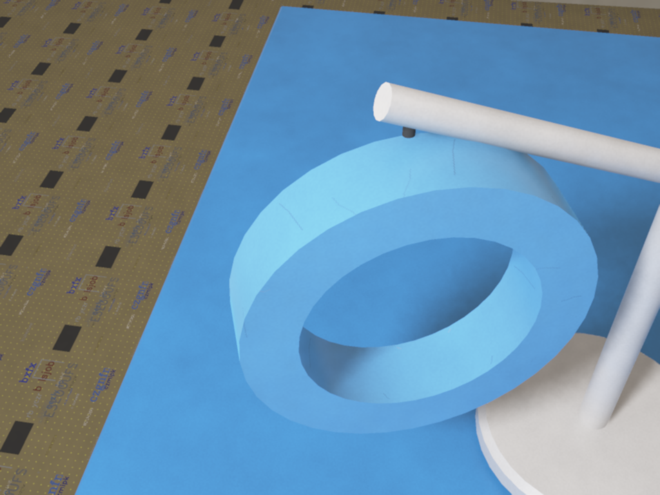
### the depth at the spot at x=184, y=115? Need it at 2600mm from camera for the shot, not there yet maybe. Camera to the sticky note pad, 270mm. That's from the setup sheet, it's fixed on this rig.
approx. 2062mm

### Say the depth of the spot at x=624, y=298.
approx. 296mm

